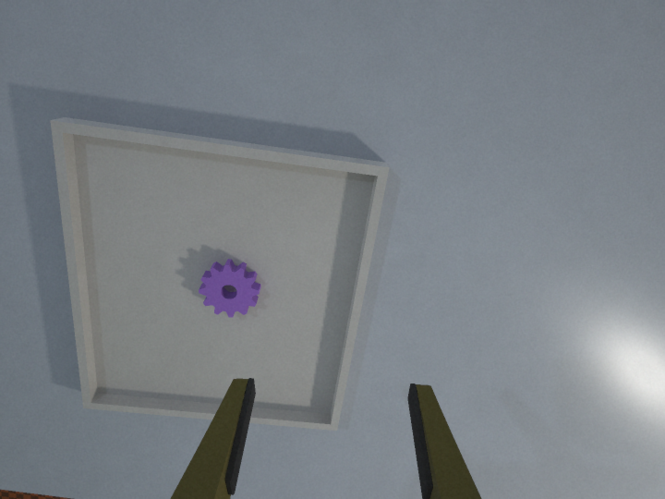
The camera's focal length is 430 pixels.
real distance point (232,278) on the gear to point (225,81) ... 10 cm.
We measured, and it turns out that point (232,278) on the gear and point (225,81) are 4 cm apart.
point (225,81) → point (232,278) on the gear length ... 4 cm.
